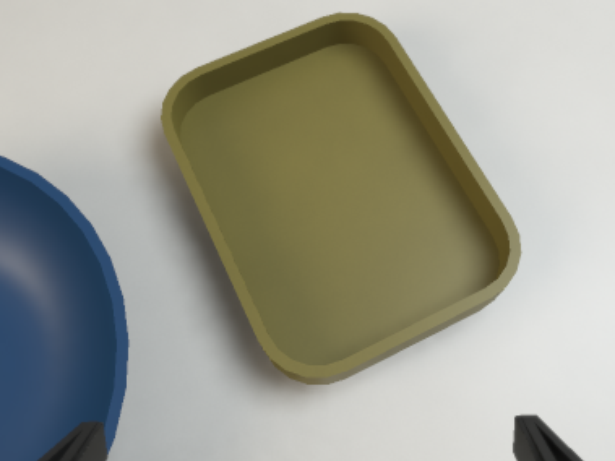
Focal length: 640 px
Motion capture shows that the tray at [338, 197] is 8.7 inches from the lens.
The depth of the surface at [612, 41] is 9.6 inches.
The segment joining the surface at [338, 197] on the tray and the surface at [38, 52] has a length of 5.2 inches.
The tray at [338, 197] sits 8.7 inches from the camera.
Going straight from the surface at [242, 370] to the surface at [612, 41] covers 7.3 inches.
